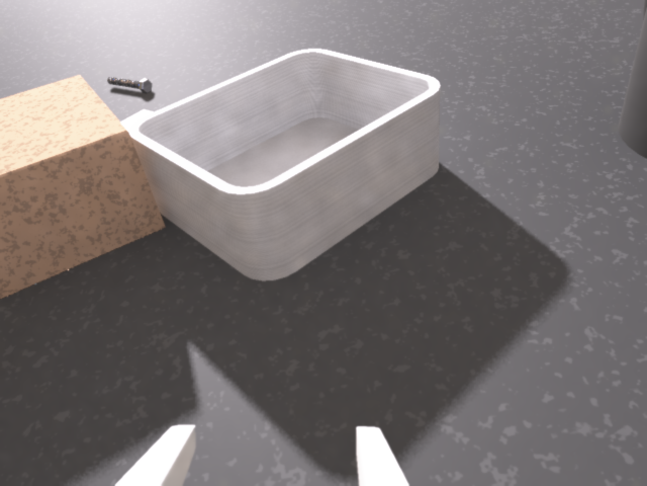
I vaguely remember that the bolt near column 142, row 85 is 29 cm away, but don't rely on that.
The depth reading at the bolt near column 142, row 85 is 40.1 cm.
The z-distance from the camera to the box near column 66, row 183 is 22.7 cm.
